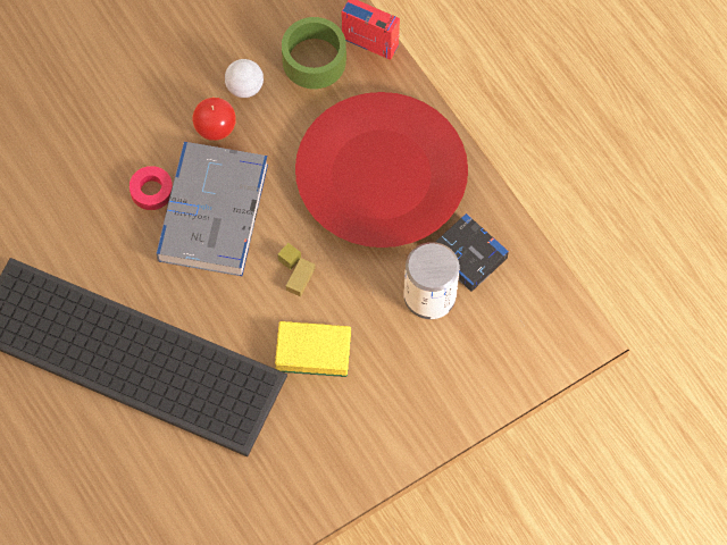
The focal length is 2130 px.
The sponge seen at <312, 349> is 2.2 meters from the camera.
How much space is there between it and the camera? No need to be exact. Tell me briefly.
2.2 meters.
